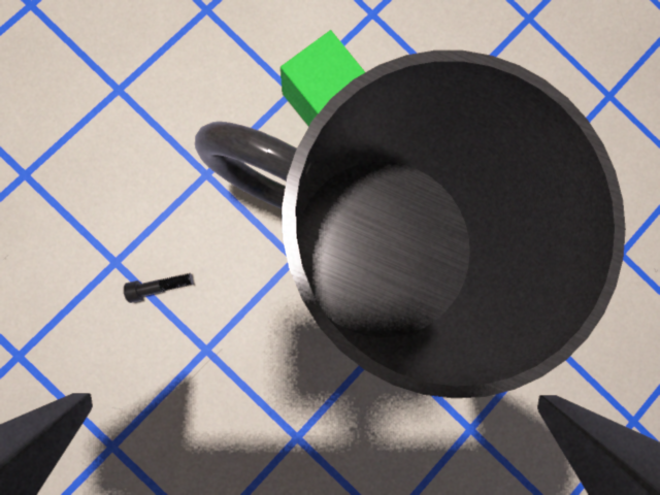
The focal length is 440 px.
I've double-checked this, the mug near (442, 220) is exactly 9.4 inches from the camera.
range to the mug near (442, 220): 9.4 inches
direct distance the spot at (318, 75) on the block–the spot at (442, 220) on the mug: 3.9 inches
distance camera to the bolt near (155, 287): 8.7 inches
